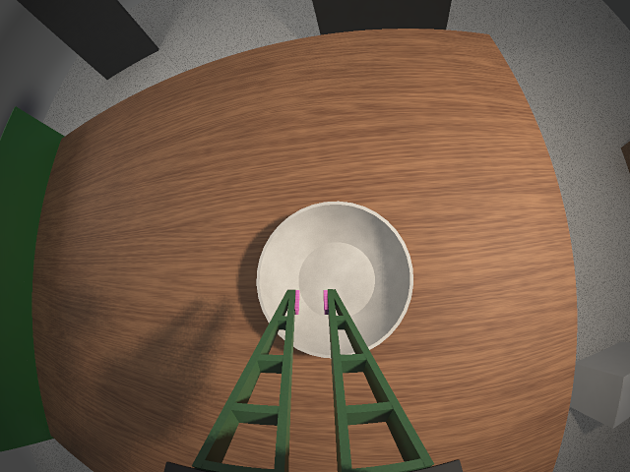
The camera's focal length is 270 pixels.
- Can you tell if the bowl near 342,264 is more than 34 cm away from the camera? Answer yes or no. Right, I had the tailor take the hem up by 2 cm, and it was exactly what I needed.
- No.
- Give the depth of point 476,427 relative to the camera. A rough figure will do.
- About 20 cm.
